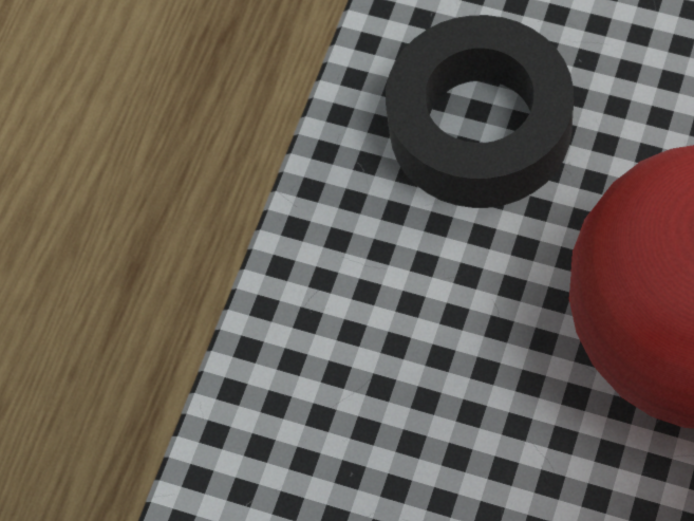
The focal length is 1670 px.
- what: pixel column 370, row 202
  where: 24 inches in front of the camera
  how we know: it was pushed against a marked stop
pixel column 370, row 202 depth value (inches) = 24
